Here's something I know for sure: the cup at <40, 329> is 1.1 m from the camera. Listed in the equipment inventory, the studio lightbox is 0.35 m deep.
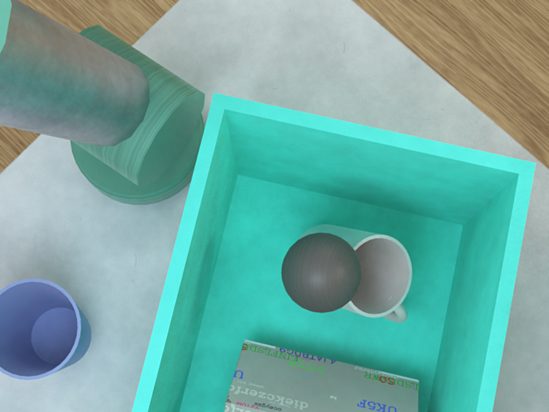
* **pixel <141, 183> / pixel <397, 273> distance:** 0.31 m
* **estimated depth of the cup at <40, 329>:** 1.1 m
